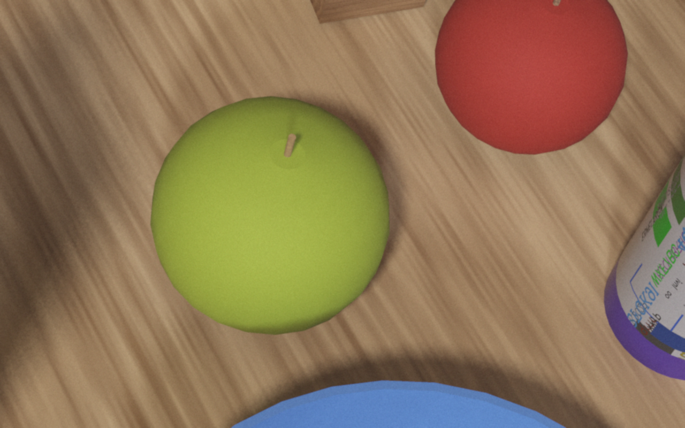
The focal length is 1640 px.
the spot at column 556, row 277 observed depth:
63.3 centimeters
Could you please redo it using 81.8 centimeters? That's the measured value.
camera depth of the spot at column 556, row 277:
81.8 centimeters
